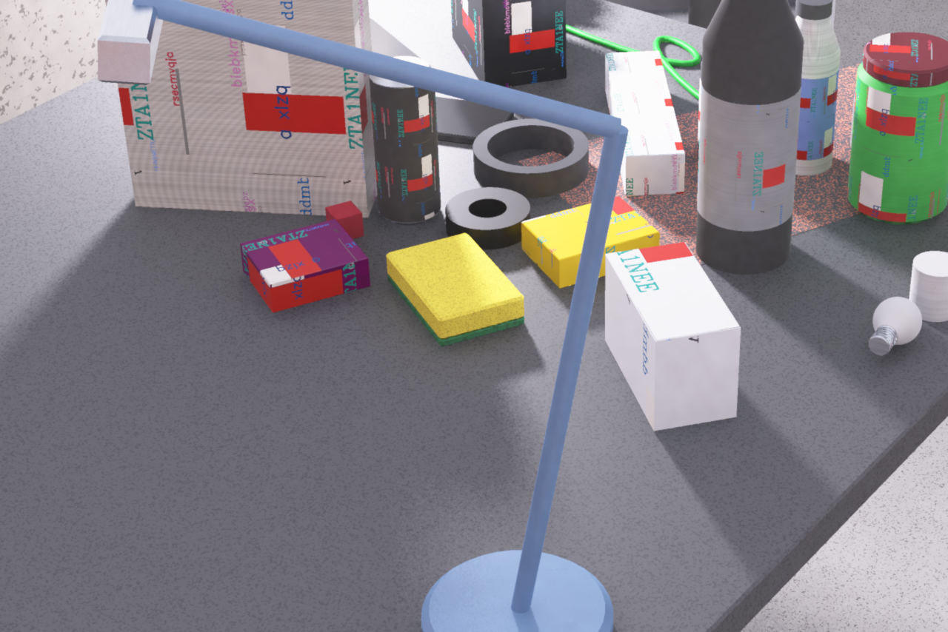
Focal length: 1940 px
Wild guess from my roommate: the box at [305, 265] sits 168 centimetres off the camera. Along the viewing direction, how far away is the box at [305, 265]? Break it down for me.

True span ≈ 9.1 cm
Edge pixels: (250, 279), (361, 249)
Apparent span = sqrt((361 - 250)^2 + (279 - 249)^2) = 115 px
Depth = focal length * true span / apparent span = 1940 * 9.1 / 115 = 153.5 cm
